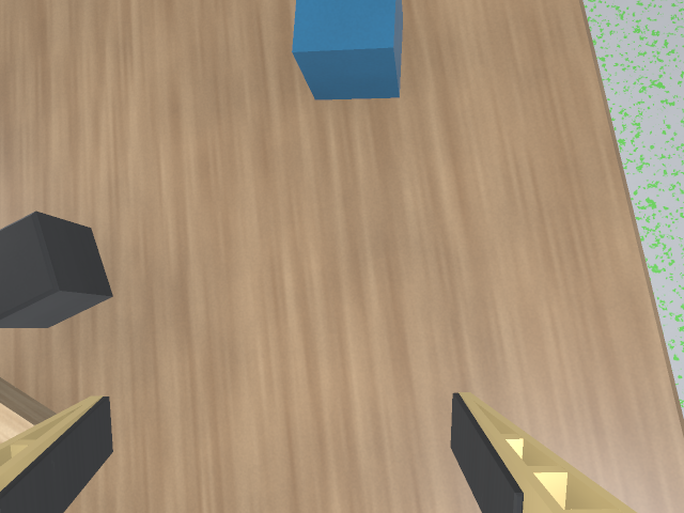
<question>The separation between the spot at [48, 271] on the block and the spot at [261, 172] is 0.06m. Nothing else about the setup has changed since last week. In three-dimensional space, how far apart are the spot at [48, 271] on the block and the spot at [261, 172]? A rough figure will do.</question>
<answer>The direct distance between the spot at [48, 271] on the block and the spot at [261, 172] works out to 0.06m.</answer>
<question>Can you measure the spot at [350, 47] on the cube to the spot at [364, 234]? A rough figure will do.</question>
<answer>A string stretched from the spot at [350, 47] on the cube to the spot at [364, 234] would measure 0.05m.</answer>
